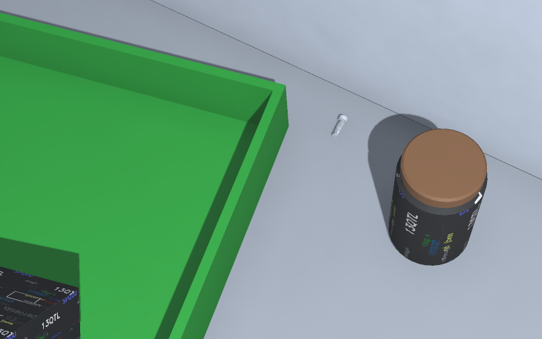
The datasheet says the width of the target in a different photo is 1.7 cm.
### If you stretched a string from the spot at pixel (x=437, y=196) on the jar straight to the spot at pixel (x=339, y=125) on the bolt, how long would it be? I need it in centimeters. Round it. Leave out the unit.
21

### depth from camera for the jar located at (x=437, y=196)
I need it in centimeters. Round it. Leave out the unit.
72

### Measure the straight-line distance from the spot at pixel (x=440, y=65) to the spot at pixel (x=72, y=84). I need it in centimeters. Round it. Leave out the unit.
40

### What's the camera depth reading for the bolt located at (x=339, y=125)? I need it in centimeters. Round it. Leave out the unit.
90

